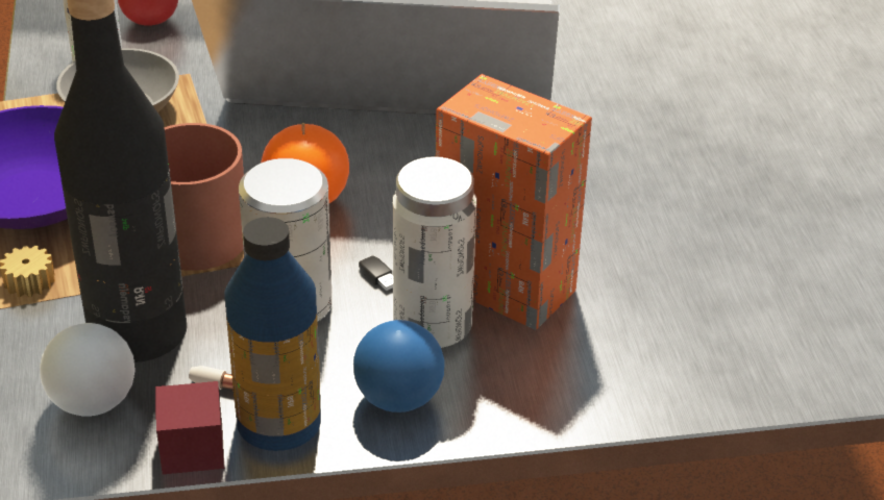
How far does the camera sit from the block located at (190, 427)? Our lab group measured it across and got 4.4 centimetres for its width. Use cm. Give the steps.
Actual size = 4.4 cm, as given
Edge pixels: (156, 430), (221, 424)
Size in pixels = √((221 − 156)² + (430 − 424)²) = 65 px
Focal length ≈ 1560 px
Depth = focal length × actual size / size in pixels = 1560 × 4.4 / 65 = 105.6 cm
